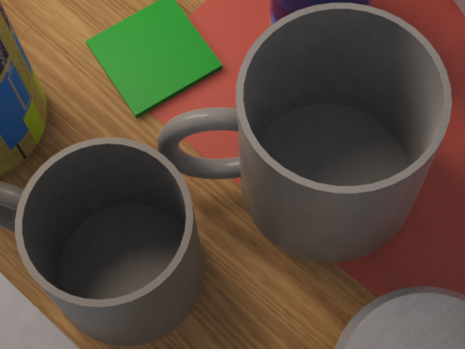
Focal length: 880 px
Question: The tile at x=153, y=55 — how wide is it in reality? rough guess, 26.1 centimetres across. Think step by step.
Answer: Distance from the camera ~ 46.9 cm
Edges: (110, 79), (196, 29)
Span in pixels = sqrt((196 - 110)**2 + (79 - 29)**2) = 99 px
True span = distance from the camera * span in pixels / focal length = 46.9 * 99 / 880 = 5.3 cm
